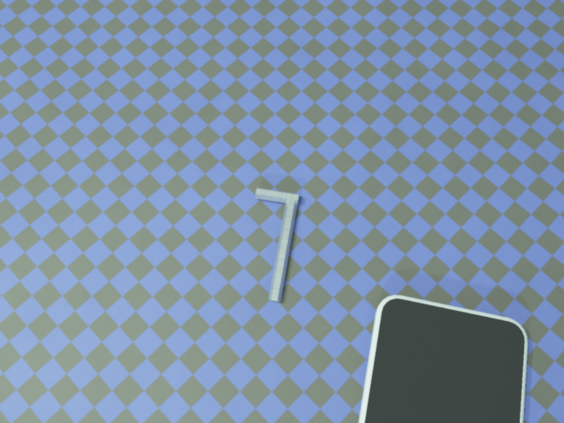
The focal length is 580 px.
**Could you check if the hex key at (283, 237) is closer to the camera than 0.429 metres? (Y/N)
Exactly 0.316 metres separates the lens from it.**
Y

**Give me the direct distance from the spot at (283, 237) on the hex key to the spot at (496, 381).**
Measured in 3D, the distance from the spot at (283, 237) on the hex key to the spot at (496, 381) is 0.13 metres.

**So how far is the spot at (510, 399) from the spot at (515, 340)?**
The spot at (510, 399) and the spot at (515, 340) are 0.029 metres apart.

